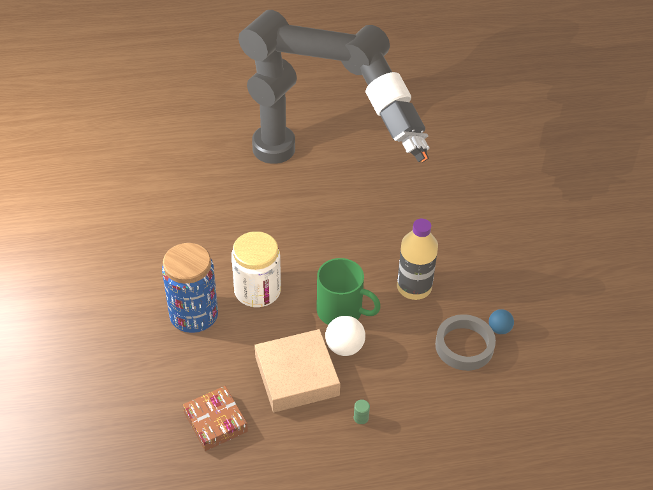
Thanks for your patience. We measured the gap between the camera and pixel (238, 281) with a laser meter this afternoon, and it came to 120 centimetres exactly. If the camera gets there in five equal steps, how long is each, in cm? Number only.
24
